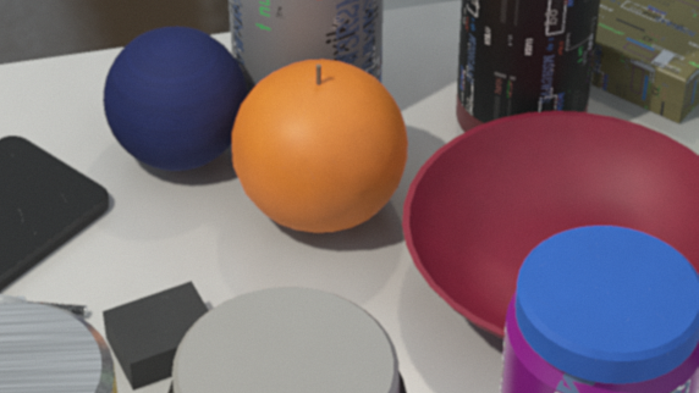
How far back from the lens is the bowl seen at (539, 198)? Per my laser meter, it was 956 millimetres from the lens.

956 millimetres

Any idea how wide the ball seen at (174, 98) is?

75 millimetres

